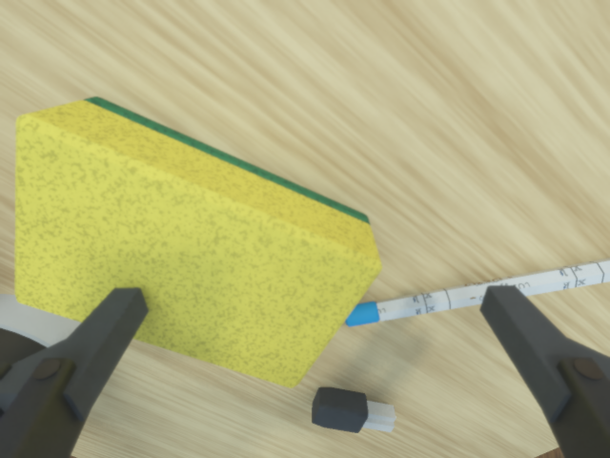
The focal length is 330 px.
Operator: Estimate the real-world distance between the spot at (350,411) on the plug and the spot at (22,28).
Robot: around 18.3 centimeters
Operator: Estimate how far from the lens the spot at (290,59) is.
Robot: around 9.2 centimeters
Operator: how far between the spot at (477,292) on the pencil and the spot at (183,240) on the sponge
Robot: around 10.5 centimeters
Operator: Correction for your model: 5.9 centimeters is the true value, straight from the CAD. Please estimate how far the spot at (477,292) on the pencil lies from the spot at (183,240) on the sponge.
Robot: 5.9 centimeters
